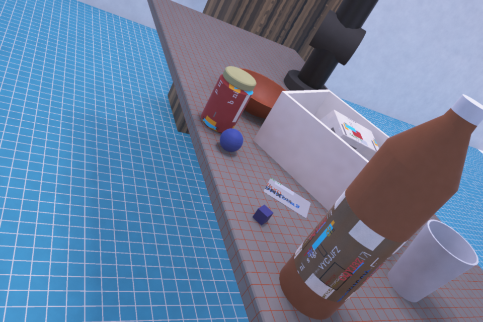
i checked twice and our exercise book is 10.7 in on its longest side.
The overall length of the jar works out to 4.9 in.
